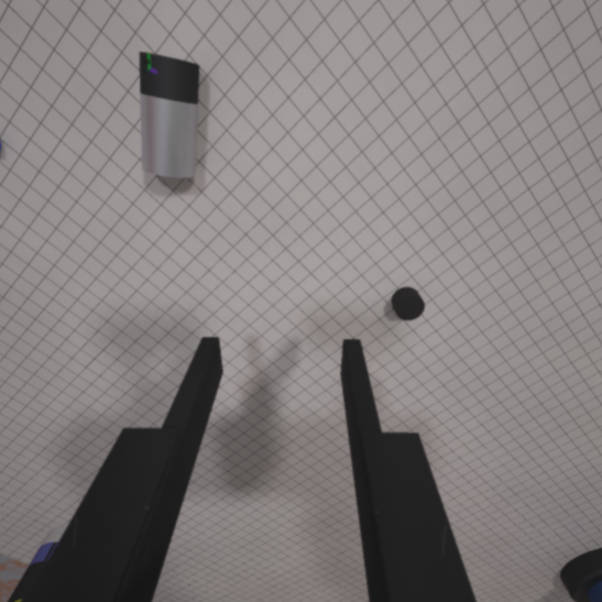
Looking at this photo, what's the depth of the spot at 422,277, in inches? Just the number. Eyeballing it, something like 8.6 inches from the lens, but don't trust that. 9.1
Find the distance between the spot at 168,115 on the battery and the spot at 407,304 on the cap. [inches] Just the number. 6.5
